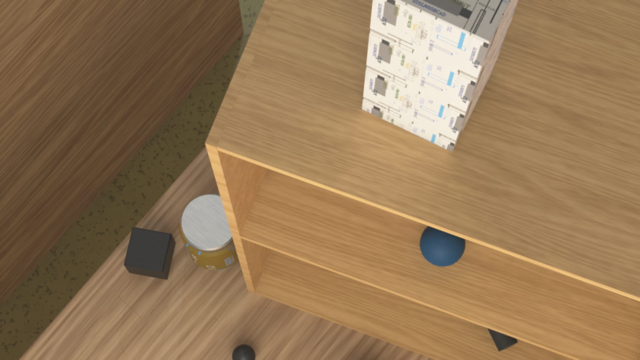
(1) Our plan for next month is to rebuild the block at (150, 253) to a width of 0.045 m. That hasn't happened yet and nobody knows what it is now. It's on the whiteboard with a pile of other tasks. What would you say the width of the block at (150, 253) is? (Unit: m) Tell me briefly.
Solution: Around 0.052 m across.
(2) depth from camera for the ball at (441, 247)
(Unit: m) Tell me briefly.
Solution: Looks like 1.123 m.
